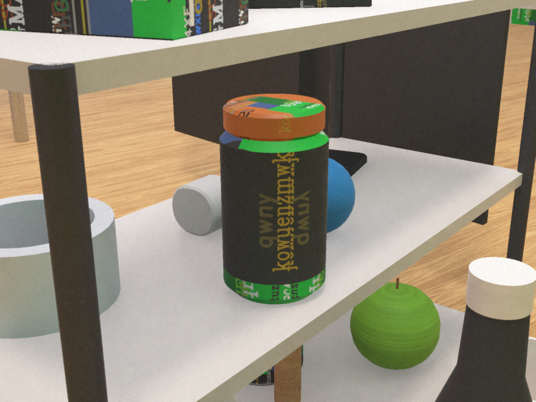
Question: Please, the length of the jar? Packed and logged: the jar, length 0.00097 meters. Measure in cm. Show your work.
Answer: 0.00097 meters can't be right, so I'll go by the picture.
Depth ≈ 40.9 cm
Opposite edges: (274, 94), (274, 304)
Size in pixels = 304 − 94 = 210 px
Focal length ≈ 700 px
True size = depth × size in pixels ÷ focal length = 40.9 × 210 ÷ 700 = 12.3 cm
